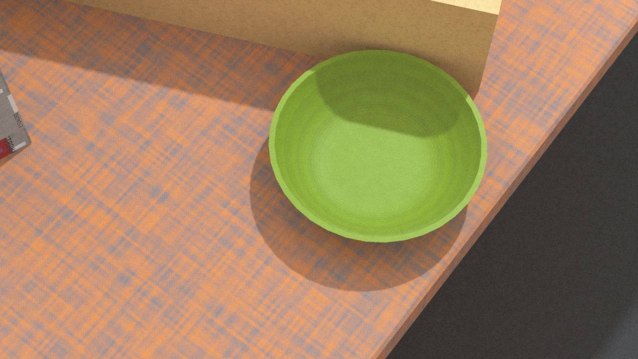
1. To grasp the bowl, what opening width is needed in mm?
About 113 millimeters
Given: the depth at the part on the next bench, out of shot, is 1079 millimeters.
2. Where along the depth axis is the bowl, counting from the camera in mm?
About 642 millimeters
